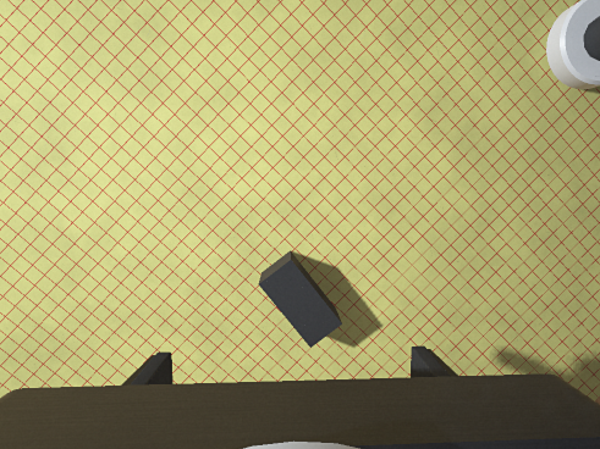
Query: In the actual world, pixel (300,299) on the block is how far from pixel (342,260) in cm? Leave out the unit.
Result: 7.1
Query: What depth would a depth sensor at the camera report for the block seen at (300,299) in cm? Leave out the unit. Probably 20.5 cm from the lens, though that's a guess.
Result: 31.8
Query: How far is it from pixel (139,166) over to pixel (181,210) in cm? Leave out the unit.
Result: 6.1
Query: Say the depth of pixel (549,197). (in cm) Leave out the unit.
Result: 36
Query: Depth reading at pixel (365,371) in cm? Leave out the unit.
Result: 37.6
